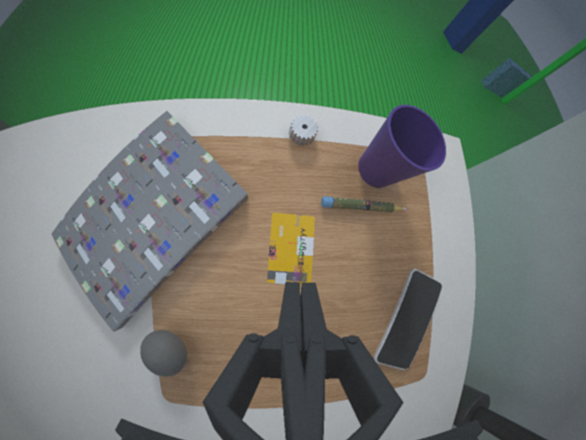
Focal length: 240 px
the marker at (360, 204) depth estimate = 30.6 cm
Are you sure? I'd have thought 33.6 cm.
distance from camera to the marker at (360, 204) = 30.6 cm
